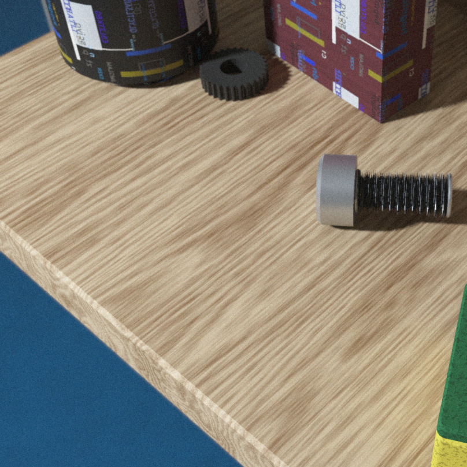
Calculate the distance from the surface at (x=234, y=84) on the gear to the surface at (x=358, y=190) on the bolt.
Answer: Around 11 cm.
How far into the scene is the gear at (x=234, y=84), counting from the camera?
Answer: Around 42.2 cm.
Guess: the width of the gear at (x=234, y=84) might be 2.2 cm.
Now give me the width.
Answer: Around 3.5 cm.
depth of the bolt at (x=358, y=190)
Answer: Around 35.1 cm.
